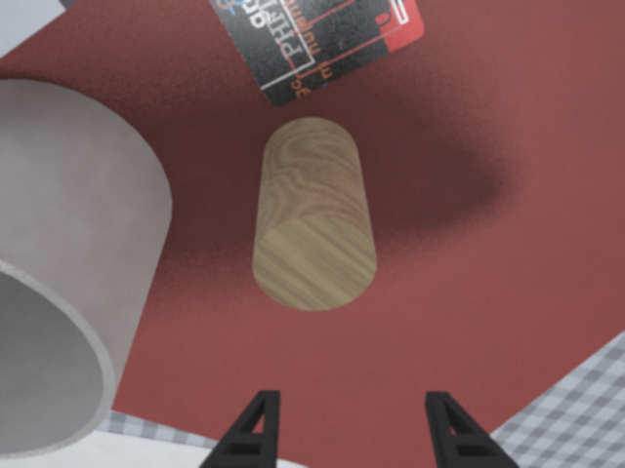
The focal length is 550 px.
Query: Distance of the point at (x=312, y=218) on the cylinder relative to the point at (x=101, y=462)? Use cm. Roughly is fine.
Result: 166 cm
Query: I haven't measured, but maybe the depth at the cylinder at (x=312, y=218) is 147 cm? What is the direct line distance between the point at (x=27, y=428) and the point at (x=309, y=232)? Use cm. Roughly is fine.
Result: 11 cm
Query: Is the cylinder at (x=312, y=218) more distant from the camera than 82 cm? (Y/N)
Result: N
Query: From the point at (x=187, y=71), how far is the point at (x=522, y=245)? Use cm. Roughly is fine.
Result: 14 cm
